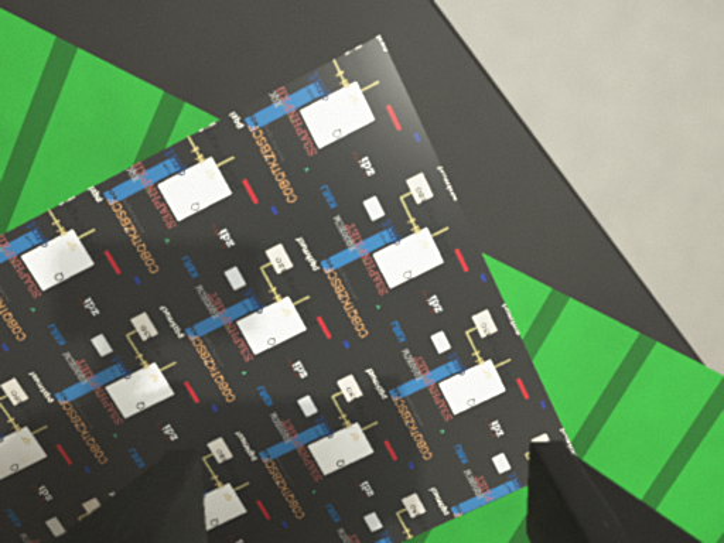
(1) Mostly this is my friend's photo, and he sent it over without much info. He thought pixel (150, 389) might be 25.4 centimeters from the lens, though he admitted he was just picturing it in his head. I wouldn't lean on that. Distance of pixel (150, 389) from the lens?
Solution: Approximately 21.1 centimeters.
